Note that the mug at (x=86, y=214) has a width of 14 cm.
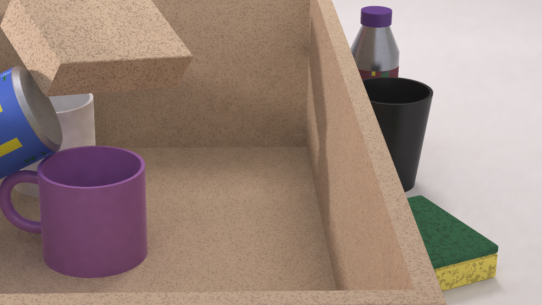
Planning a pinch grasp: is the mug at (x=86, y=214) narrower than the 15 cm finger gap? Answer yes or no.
yes

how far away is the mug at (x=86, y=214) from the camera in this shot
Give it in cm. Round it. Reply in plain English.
Depth: 104 cm.

